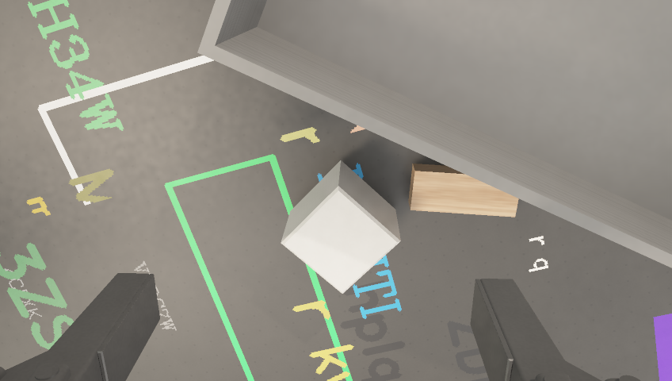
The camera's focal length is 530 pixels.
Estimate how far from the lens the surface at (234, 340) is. ~10.7 inches
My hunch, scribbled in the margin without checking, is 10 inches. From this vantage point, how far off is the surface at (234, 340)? ~10.7 inches
